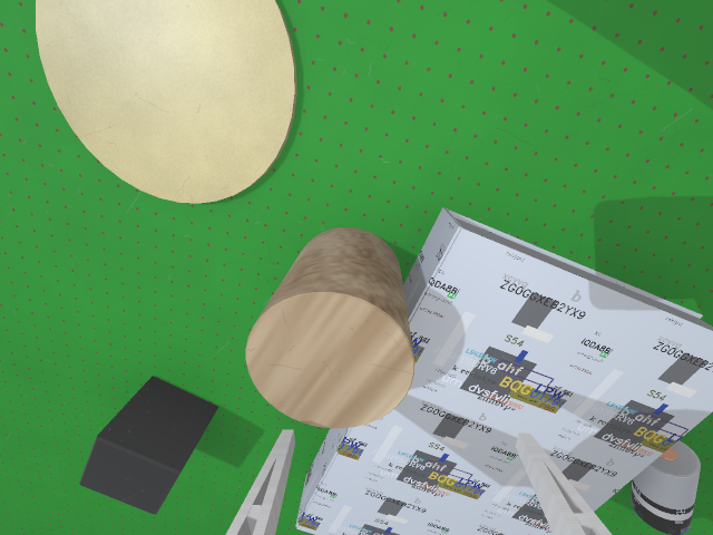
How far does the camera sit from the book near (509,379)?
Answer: 13.7 cm
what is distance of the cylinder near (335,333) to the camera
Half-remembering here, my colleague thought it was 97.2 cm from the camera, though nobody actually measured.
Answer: 9.3 cm
